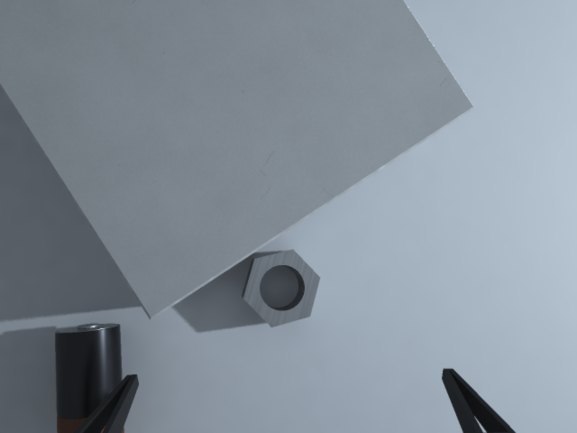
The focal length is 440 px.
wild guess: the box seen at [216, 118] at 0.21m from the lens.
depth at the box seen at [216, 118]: 0.153m
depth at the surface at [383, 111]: 0.162m
